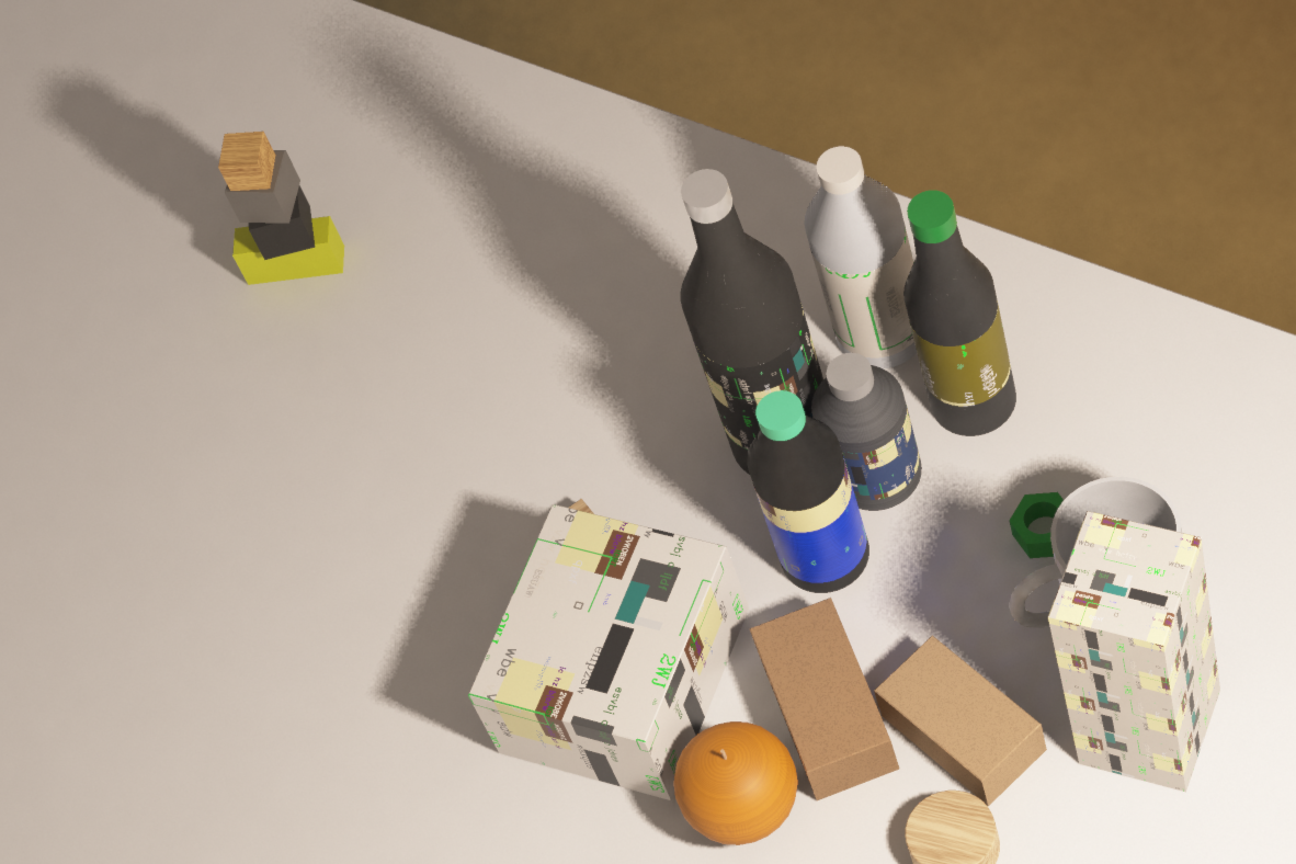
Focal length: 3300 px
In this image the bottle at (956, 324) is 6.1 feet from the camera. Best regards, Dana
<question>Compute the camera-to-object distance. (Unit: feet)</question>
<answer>6.1</answer>
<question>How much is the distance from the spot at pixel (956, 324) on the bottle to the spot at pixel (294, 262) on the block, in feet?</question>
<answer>1.6</answer>
